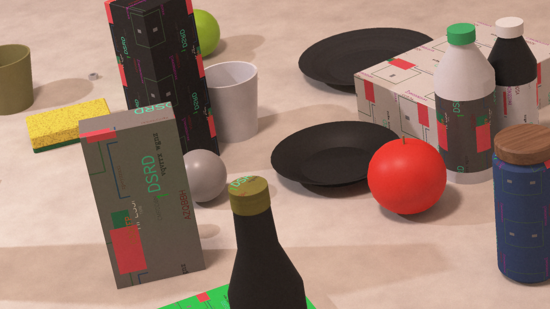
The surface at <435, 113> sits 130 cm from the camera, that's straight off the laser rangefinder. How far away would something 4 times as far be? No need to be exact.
520 cm
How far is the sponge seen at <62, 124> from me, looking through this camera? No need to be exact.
150 cm
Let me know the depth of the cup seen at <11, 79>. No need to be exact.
158 cm
